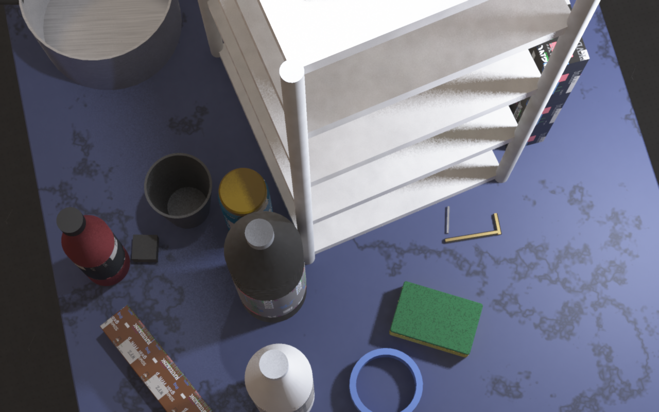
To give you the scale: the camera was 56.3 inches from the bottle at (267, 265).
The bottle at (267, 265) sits 56.3 inches from the camera.
